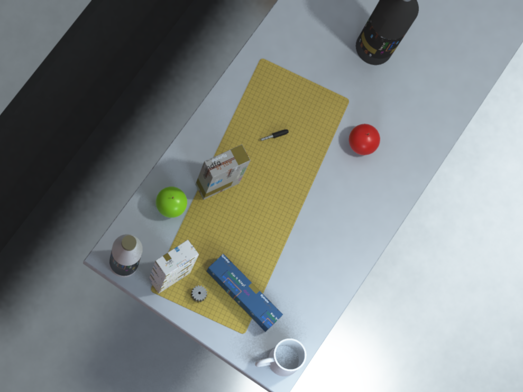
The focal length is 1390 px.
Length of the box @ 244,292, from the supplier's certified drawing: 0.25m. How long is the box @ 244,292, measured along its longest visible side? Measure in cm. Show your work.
Real size = 25.0 cm, as given
So the length is 25.0 cm.
